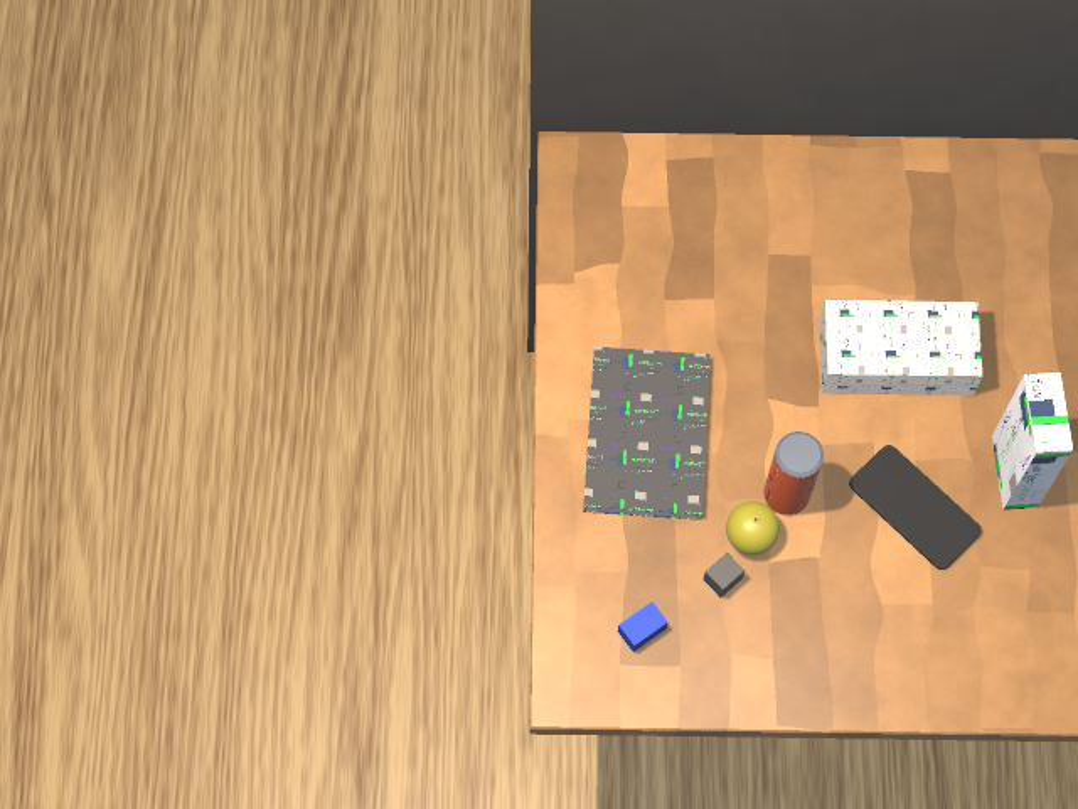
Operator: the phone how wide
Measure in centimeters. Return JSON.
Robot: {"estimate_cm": 7}
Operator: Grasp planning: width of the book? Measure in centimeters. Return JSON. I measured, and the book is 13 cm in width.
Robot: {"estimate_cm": 13}
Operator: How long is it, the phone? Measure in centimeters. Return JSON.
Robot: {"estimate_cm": 14}
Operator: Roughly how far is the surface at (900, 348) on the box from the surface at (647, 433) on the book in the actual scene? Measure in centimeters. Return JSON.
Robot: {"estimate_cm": 30}
